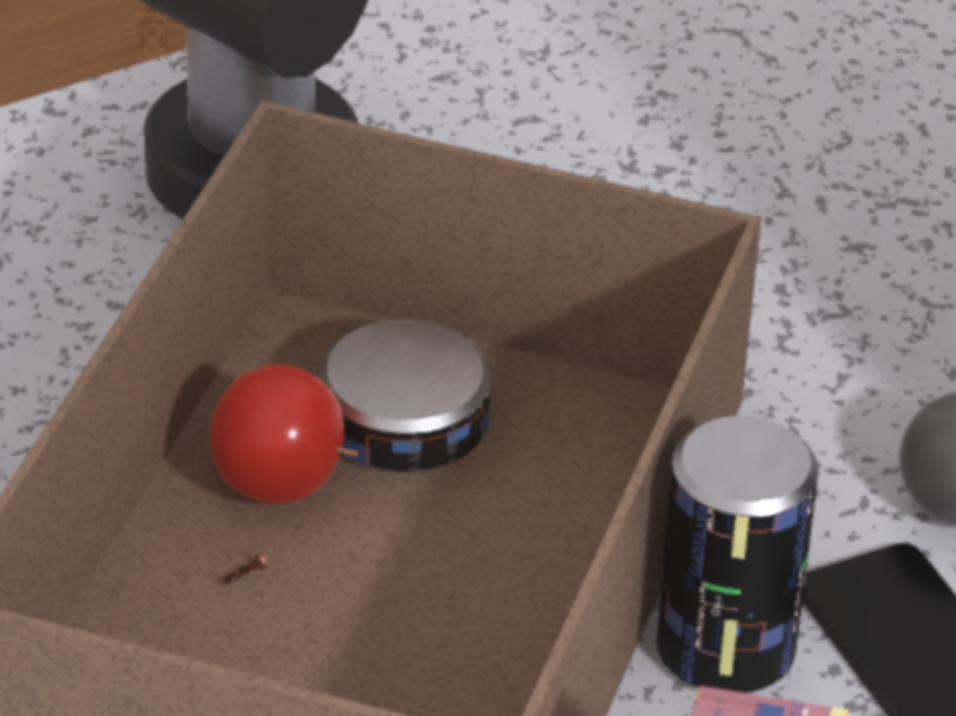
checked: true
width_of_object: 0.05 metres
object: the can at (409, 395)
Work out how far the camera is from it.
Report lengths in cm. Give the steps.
Physical span = 5.0 cm (given)
Edges: (336, 396), (489, 396)
Apparent span = 489 - 336 = 153 px
Focal length: about 3570 px
Depth = focal length * physical span / apparent span = 3570 * 5.0 / 153 = 116.7 cm
